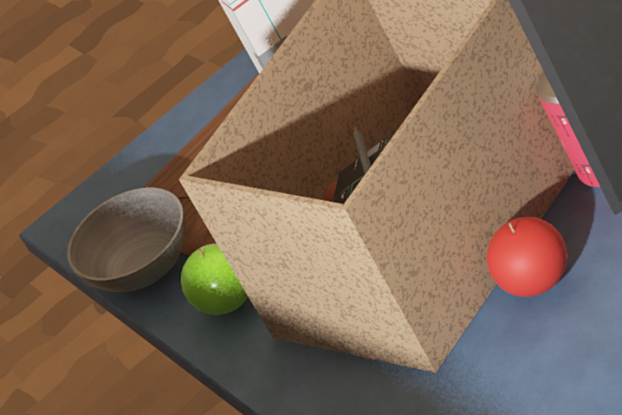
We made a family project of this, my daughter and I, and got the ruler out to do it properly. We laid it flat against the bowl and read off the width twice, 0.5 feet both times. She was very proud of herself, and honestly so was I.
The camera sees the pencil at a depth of 14.2 feet.
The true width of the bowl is 0.5 feet.
